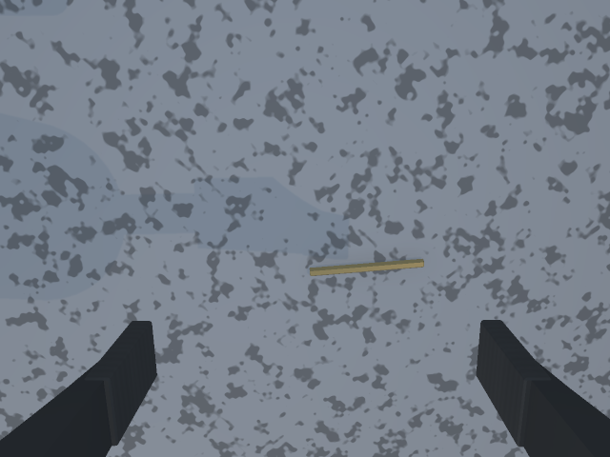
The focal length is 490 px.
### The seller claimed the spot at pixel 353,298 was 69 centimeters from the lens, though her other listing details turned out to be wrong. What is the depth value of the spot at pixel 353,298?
25.9 centimeters

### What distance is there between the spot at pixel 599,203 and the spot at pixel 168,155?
21.7 centimeters

